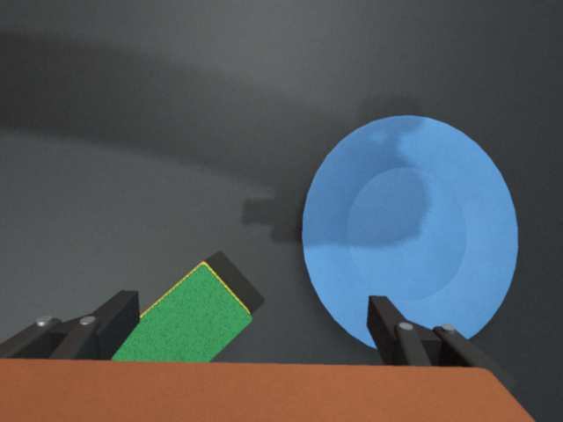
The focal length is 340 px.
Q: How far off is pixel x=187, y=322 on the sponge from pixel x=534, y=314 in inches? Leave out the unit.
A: 54.2
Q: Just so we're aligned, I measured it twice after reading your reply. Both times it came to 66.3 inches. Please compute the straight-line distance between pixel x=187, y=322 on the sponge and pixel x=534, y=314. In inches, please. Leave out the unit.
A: 66.3
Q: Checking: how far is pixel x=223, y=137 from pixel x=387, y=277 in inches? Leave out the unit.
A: 10.9
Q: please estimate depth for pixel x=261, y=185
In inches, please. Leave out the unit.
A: 16.9
